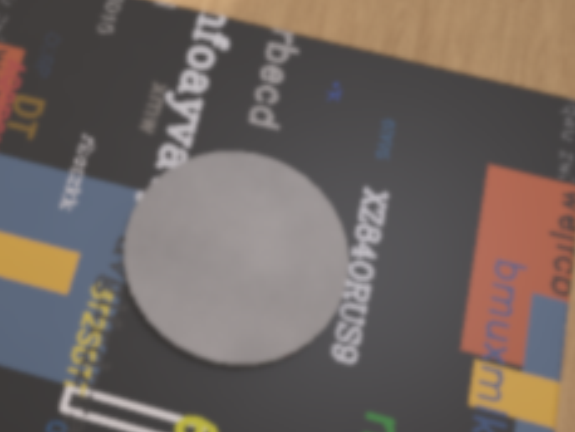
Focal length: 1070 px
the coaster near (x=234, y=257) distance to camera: 44.3 cm
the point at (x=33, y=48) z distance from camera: 46.9 cm
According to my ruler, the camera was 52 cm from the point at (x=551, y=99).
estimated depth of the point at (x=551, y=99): 52 cm
